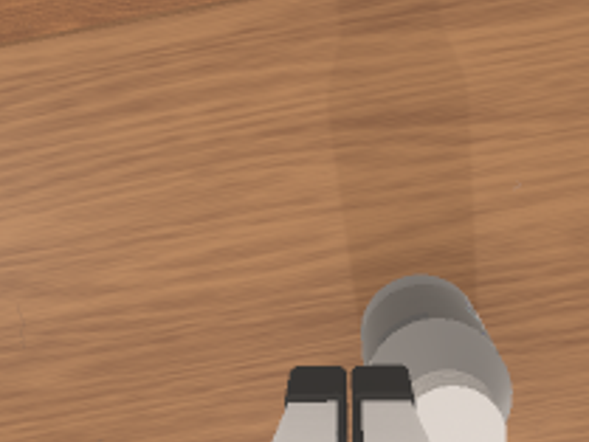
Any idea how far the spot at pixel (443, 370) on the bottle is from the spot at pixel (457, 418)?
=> approximately 1.6 cm
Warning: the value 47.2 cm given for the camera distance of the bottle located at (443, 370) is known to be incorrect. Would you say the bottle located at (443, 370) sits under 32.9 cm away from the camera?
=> yes
